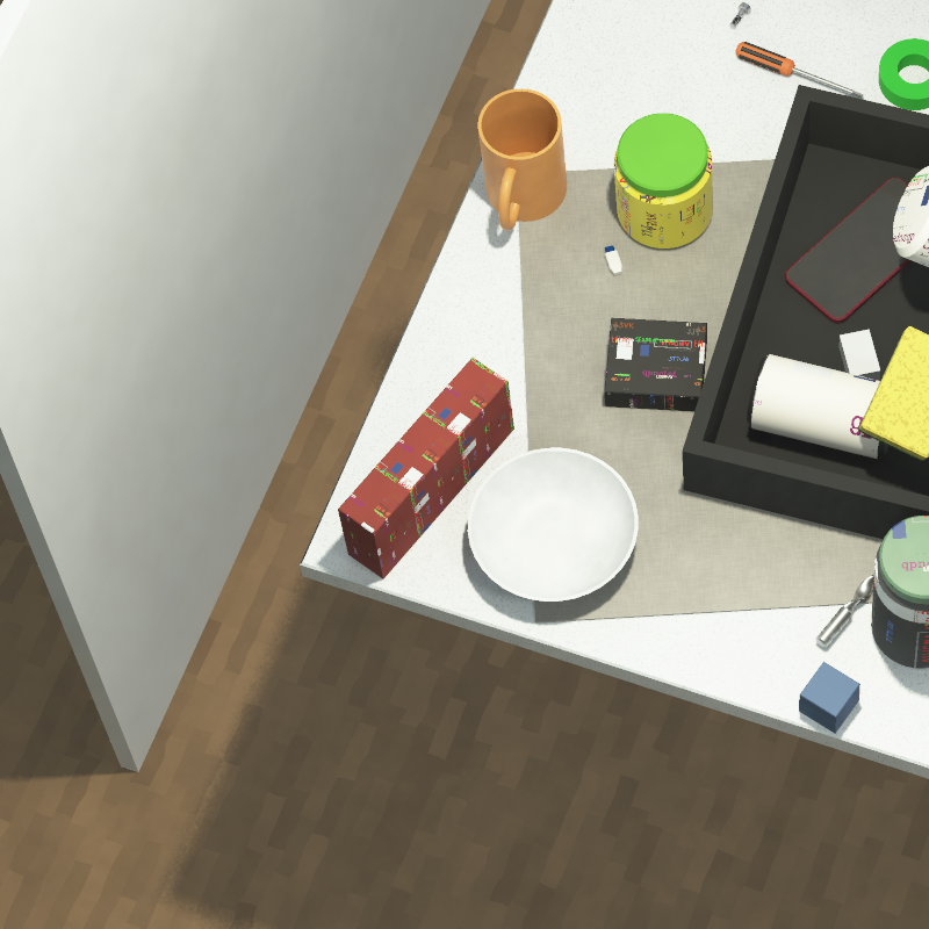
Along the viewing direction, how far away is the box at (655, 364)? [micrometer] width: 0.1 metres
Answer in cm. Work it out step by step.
Real size = 10.0 cm (as stated)
Opposite edges: (608, 362), (704, 367)
Apparent size = √((704 − 608)² + (367 − 362)²) = 96 px
Focal length ≈ 3700 px
Distance = focal length × real size / apparent size = 3700 × 10.0 / 96 = 385.4 cm
